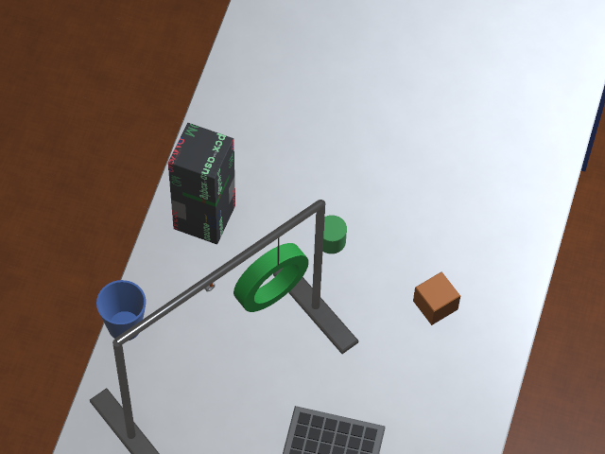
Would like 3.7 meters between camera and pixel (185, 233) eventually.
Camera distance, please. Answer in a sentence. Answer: The distance between the lens and pixel (185, 233) is 2.93 meters.
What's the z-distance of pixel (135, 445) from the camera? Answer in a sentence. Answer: The distance from the camera to pixel (135, 445) is 2.76 meters.
